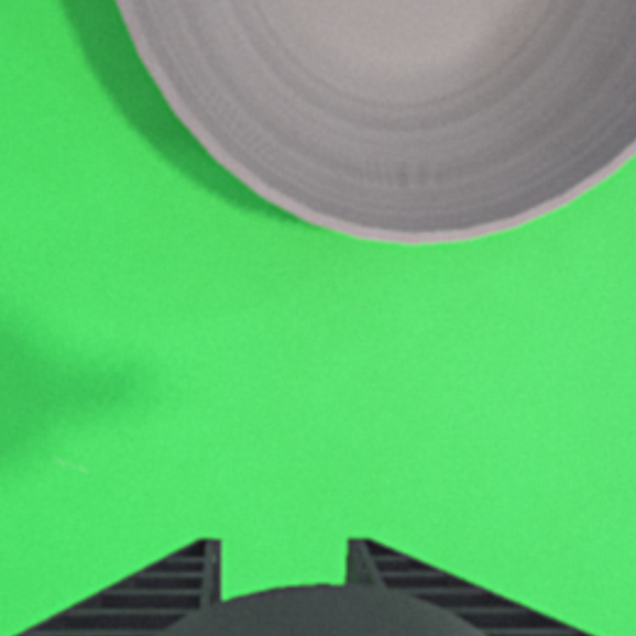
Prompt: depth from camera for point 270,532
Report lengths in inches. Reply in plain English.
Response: The depth of point 270,532 is 10.3 inches.

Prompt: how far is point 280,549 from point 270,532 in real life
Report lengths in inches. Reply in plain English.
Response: The segment joining point 270,532 and point 280,549 has a length of 0.3 inches.

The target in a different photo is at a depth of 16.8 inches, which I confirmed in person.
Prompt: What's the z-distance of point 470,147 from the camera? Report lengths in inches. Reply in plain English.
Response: Relative to the camera, point 470,147 sits at a depth of 9.2 inches.

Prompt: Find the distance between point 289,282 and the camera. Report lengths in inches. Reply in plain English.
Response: In camera coordinates, point 289,282 has a depth of 9.6 inches.

